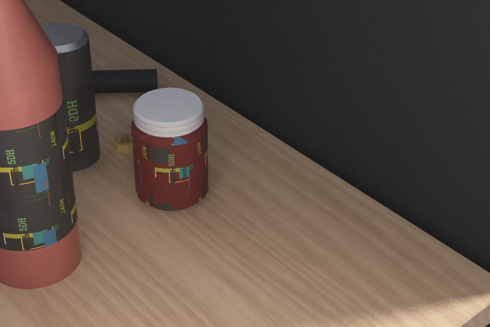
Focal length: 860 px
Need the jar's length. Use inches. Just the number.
4.2
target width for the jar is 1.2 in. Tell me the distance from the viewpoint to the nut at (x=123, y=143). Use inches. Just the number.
32.8
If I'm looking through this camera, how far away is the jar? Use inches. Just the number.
28.4
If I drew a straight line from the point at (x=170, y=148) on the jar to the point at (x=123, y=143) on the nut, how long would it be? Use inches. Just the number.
4.9
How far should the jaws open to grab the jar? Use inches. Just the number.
2.5
